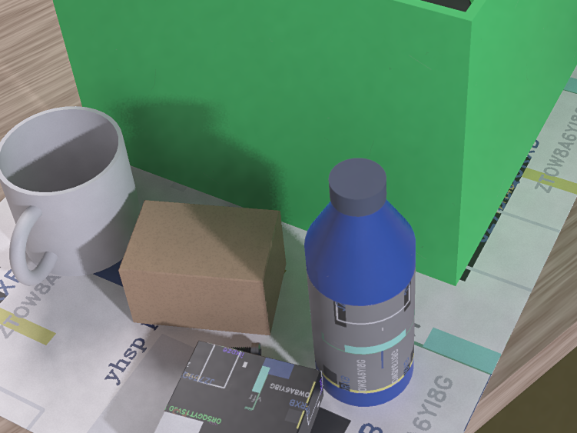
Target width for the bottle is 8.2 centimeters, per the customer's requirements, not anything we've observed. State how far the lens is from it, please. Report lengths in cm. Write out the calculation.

Real size ~ 5.9 cm
Edges: (307, 282), (415, 282)
Apparent size = 415 - 307 = 108 px
Focal length ~ 1050 px
Depth = focal length * real size / apparent size = 1050 * 5.9 / 108 = 57.4 cm
